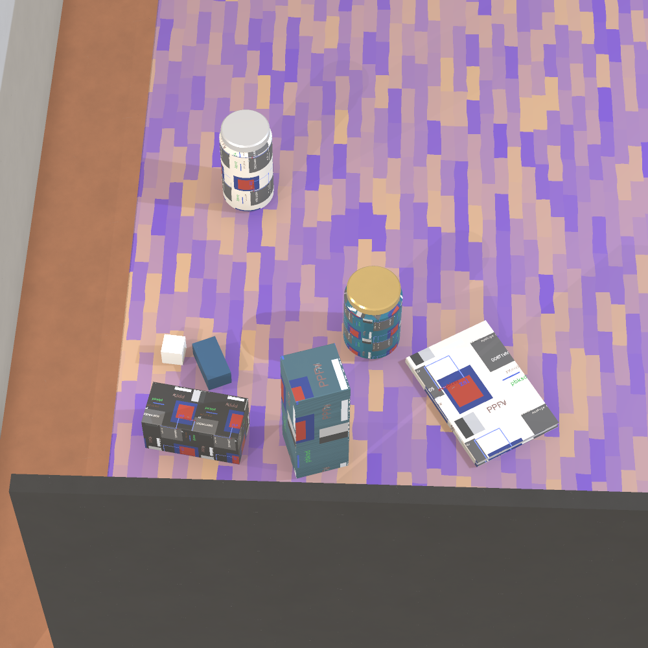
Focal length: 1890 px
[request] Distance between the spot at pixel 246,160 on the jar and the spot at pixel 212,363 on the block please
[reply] 1ft.
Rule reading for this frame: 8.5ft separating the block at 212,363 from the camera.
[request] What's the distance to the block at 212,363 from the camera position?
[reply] 8.5ft.
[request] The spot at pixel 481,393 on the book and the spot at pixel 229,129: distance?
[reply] 1.7ft.
